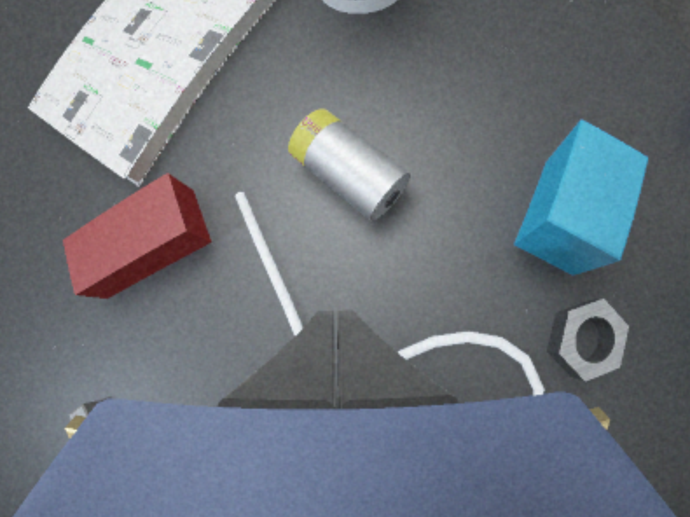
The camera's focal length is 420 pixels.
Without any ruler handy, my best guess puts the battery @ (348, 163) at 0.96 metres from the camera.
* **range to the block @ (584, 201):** 0.163 metres
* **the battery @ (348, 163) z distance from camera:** 0.207 metres
